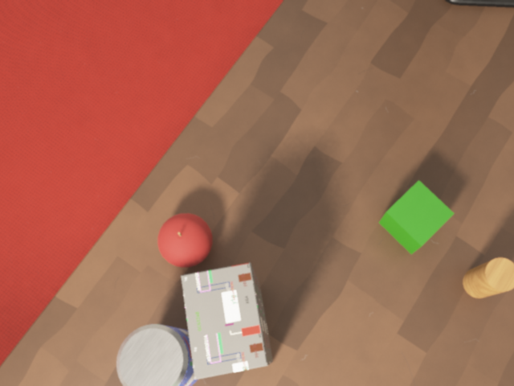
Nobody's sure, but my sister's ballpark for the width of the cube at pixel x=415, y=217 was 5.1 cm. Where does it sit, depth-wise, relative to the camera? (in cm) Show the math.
True size: about 6.6 cm
Edges: (395, 237), (435, 197)
Size in pixels = sqrt((435 - 395)^2 + (237 - 197)^2) = 57 px
Focal length: about 560 px
Distance = focal length * true size / size in pixels = 560 * 6.6 / 57 = 64.8 cm
